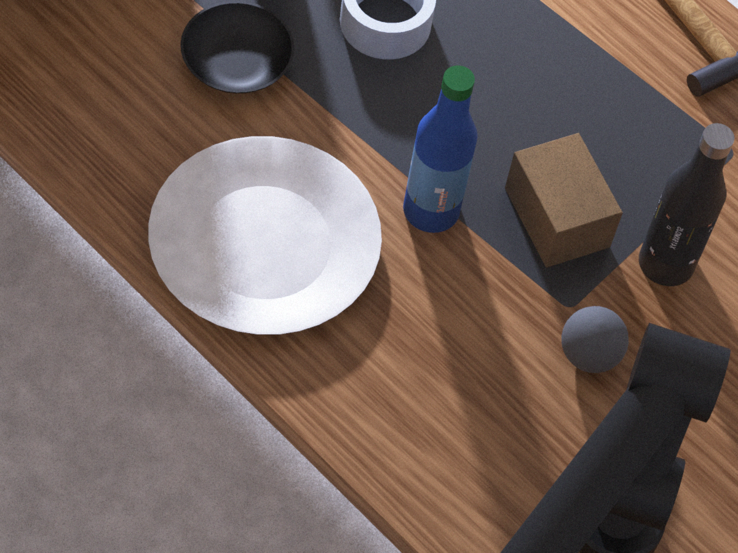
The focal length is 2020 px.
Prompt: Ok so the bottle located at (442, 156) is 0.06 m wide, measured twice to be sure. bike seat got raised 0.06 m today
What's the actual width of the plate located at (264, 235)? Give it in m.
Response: 0.24 m

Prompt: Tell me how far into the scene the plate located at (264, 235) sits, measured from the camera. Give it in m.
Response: 2.12 m

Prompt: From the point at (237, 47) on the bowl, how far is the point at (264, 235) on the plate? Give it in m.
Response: 0.25 m

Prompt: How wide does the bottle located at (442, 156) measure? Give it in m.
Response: 0.06 m

